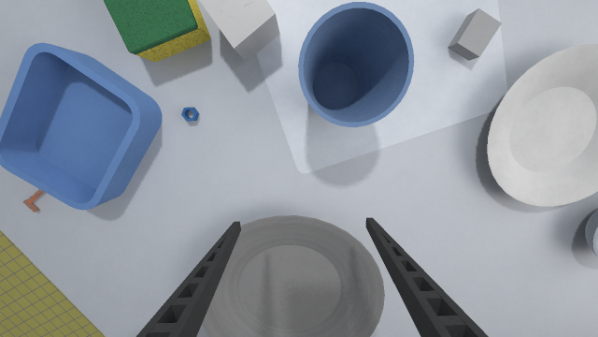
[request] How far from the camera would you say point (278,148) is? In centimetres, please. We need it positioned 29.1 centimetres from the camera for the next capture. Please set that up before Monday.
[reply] 21.9
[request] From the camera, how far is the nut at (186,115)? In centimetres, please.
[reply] 20.8
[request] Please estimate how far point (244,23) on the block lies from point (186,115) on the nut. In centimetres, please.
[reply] 10.2
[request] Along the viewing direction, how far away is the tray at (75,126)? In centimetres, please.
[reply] 21.1
